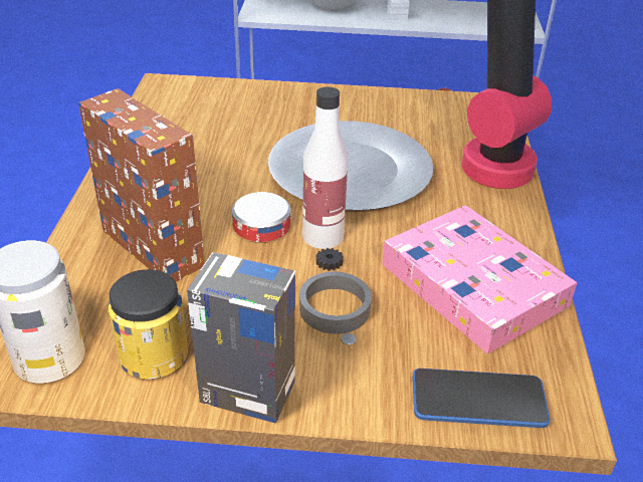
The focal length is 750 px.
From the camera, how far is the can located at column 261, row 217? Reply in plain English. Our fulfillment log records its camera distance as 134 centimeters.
That's 134 centimeters.
